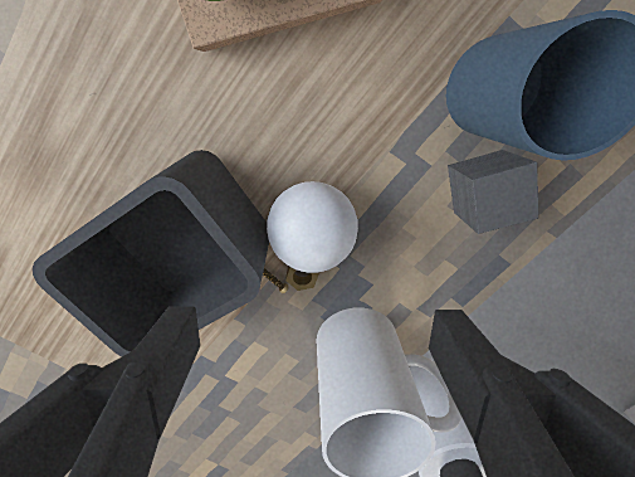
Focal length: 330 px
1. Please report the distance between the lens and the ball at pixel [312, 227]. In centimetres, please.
The z-distance from the camera to the ball at pixel [312, 227] is 21 cm.
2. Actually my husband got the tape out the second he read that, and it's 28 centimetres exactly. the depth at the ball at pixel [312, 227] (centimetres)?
Measured from the camera, the ball at pixel [312, 227] is 28 cm away.
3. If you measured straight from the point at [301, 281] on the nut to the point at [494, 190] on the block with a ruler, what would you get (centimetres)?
The point at [301, 281] on the nut and the point at [494, 190] on the block are 22.2 cm apart.
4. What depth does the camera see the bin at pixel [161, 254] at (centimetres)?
The camera sees the bin at pixel [161, 254] at a depth of 37.6 cm.
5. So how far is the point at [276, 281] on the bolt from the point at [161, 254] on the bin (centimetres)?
Between the point at [276, 281] on the bolt and the point at [161, 254] on the bin, the distance is 13.6 cm.
